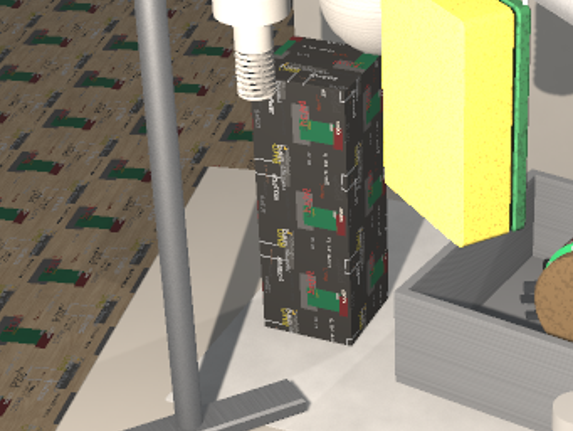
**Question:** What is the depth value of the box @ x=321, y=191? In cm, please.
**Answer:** 118.6 centimeters

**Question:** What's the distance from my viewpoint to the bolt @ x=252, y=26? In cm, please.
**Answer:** 82.4 centimeters

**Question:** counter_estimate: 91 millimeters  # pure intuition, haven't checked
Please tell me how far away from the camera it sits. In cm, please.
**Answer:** 82.4 centimeters

